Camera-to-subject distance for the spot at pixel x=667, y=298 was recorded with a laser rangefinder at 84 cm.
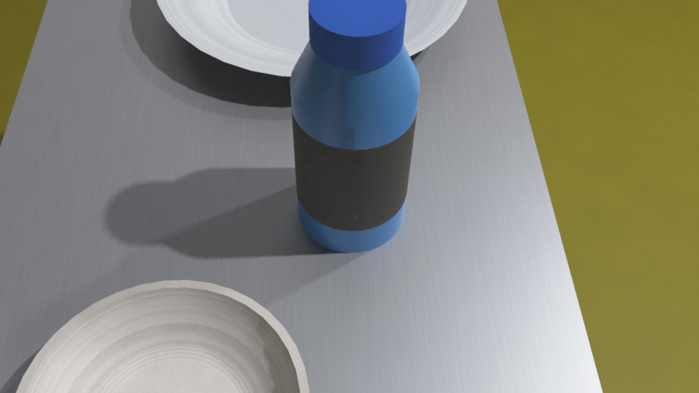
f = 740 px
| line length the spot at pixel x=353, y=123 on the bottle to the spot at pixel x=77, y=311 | 12.8 cm |
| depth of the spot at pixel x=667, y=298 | 84 cm |
